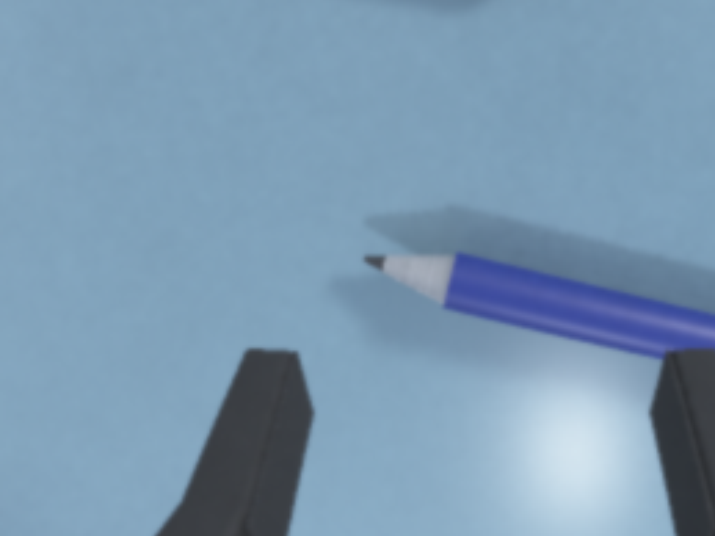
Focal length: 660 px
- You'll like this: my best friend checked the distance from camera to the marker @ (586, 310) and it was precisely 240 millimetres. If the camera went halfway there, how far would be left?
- 120 millimetres
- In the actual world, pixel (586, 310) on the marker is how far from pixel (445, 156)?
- 80 millimetres
